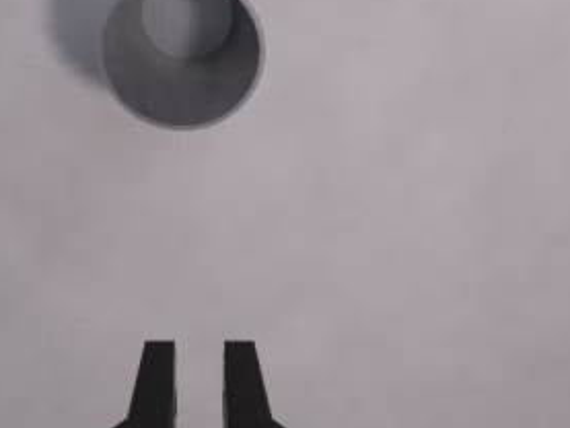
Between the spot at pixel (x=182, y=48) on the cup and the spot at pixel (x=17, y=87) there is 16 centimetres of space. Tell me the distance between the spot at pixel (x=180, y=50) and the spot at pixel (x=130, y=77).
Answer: 7.8 centimetres
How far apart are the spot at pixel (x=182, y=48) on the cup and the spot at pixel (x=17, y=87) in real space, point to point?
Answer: 16 centimetres
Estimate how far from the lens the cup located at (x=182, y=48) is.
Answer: 55.9 centimetres
